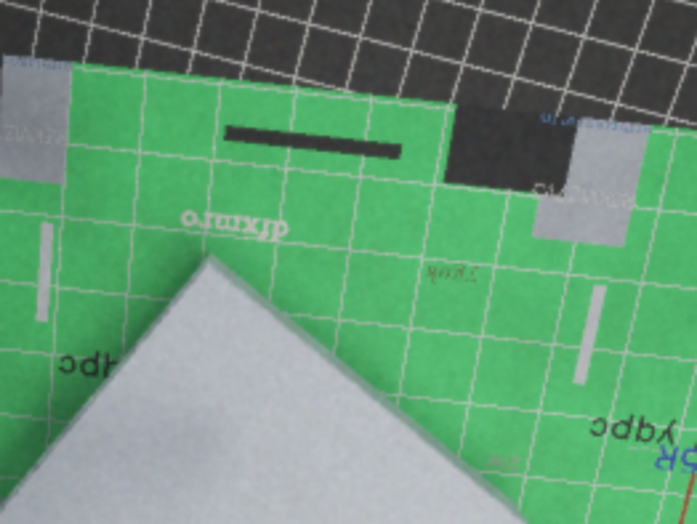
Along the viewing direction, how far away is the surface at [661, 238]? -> roughly 27.5 centimeters
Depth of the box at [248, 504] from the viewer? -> roughly 25.1 centimeters
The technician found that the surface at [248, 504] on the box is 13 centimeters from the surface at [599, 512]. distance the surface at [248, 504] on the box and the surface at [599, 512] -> 13 centimeters
